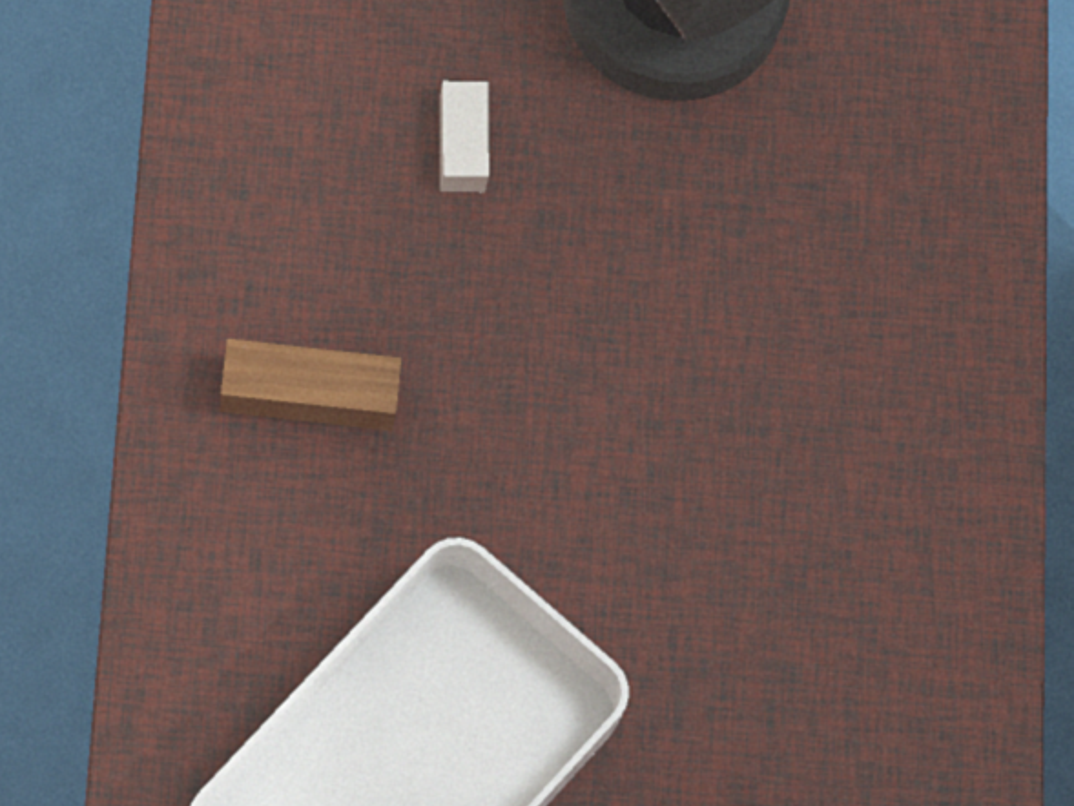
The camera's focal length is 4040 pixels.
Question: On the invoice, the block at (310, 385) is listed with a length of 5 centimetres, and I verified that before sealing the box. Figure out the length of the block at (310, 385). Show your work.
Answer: True size ≈ 5.0 cm (as stated)
No estimate is needed, so the answer is 5.0 cm.
